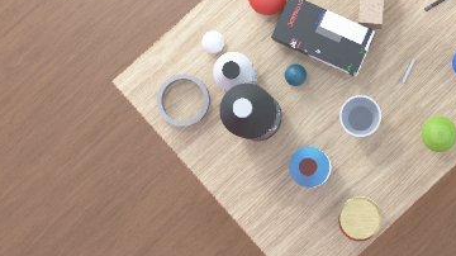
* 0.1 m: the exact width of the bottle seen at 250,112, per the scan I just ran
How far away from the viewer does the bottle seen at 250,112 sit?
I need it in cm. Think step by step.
Physical size: about 10.0 cm (your figure)
Opposite edges: (231, 132), (269, 93)
Apparent size = sqrt((269 - 231)^2 + (132 - 93)^2) = 54 px
Focal length: about 1440 px
Distance = focal length * physical size / apparent size = 1440 * 10.0 / 54 = 266.7 cm
